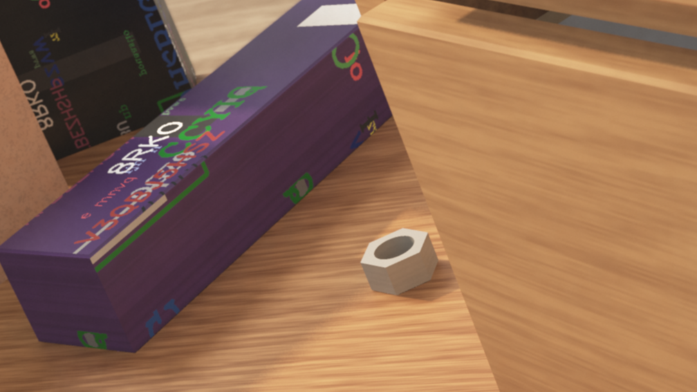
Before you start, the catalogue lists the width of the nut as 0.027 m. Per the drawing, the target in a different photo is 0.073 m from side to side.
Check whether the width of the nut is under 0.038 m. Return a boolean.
true
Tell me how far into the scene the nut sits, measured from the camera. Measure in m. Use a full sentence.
The camera is separated from the nut by 0.711 m.
